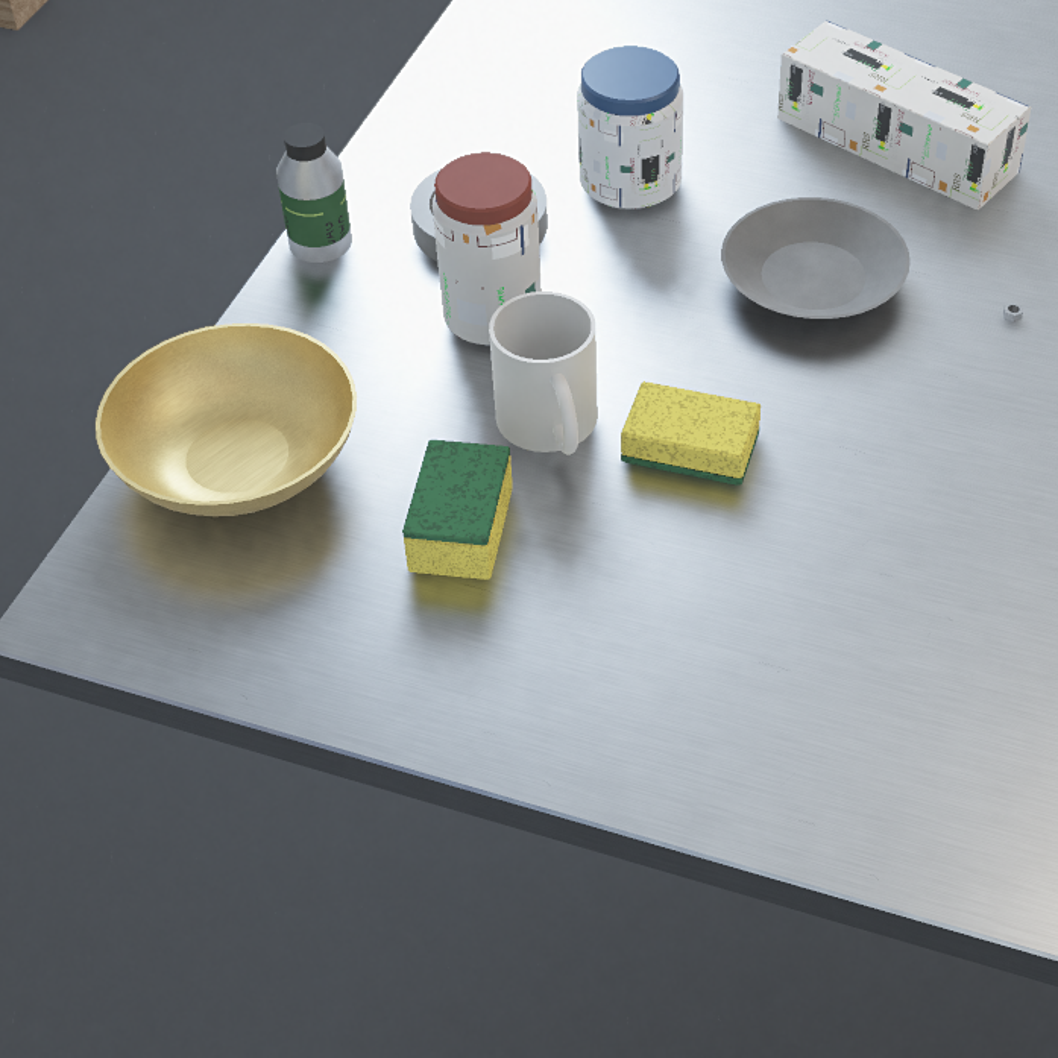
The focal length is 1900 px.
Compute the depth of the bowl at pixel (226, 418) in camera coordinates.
1.33 m
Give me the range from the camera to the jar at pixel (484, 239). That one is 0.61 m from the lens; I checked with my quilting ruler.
0.61 m
